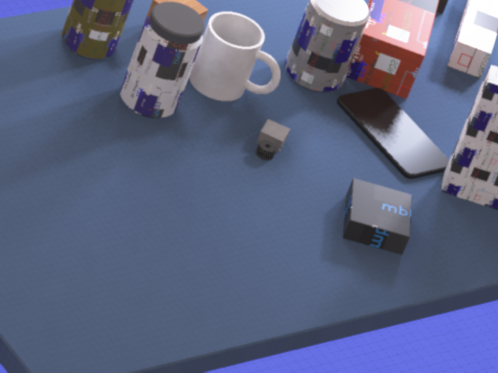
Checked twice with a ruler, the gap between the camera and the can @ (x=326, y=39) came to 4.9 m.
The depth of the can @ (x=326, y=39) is 4.9 m.
